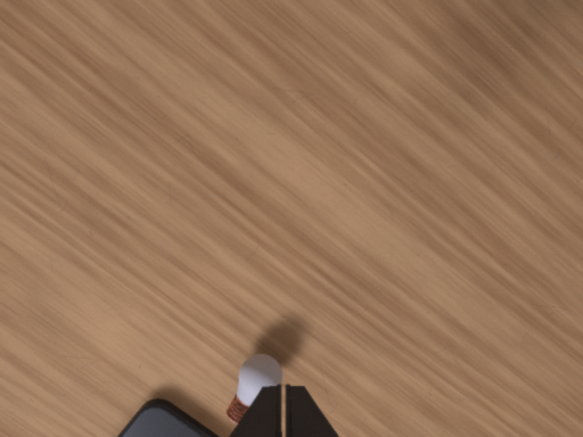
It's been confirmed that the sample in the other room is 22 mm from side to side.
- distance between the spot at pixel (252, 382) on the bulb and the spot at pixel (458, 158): 150 mm
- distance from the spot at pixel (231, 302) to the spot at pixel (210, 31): 133 mm
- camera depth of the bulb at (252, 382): 236 mm
